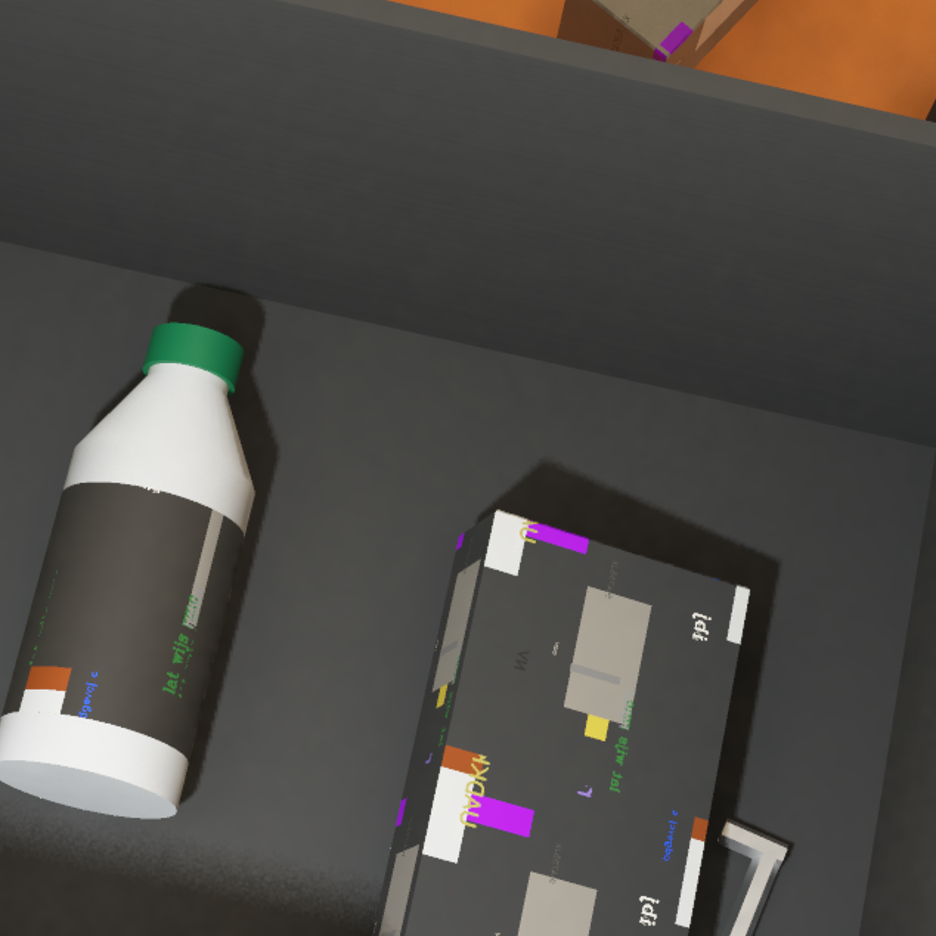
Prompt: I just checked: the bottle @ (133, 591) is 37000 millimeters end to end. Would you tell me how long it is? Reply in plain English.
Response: I think there's been a mix-up: it looks like 153 millimeters, not 37000 millimeters.

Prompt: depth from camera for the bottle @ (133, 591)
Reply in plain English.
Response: It's about 903 millimeters away.

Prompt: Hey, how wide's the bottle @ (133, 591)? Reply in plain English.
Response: Probably around 57 millimeters.

